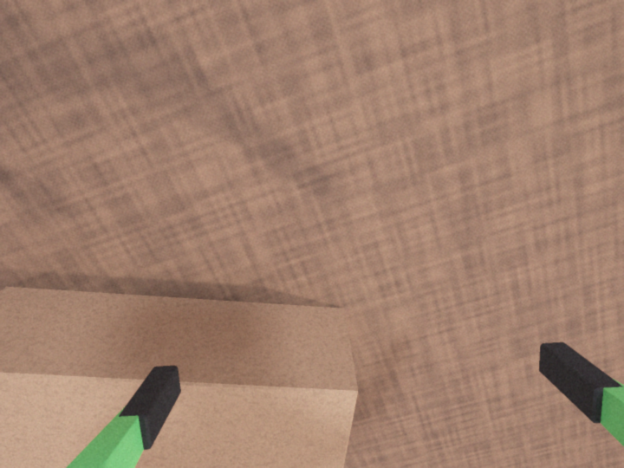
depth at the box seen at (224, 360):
6.5 in.
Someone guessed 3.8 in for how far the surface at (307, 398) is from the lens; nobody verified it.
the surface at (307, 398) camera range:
6.1 in.
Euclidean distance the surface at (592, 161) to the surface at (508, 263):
2.2 in.
